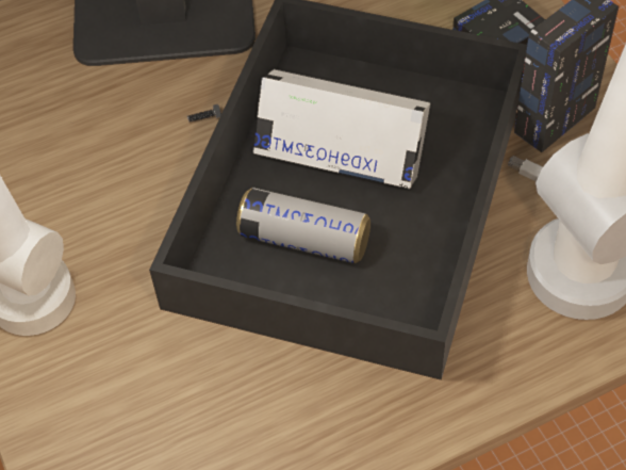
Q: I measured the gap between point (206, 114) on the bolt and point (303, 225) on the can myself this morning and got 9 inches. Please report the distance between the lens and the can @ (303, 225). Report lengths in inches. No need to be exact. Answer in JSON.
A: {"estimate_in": 50}
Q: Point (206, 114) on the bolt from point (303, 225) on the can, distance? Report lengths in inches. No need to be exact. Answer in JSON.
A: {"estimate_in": 9}
